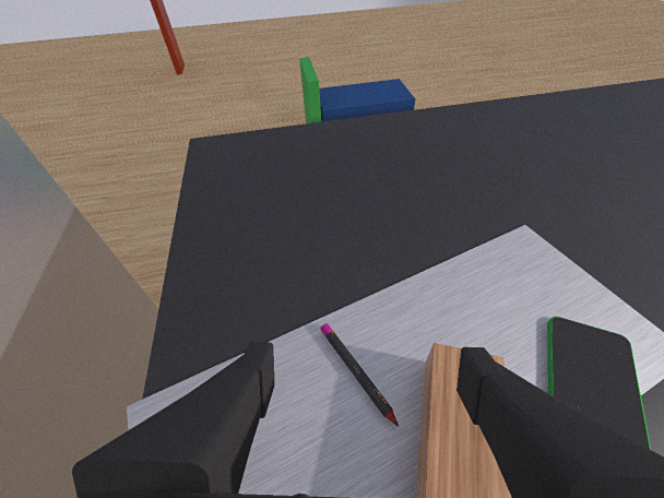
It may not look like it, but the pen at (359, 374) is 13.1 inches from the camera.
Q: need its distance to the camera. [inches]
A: 13.1
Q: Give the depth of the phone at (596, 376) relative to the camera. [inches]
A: 12.8
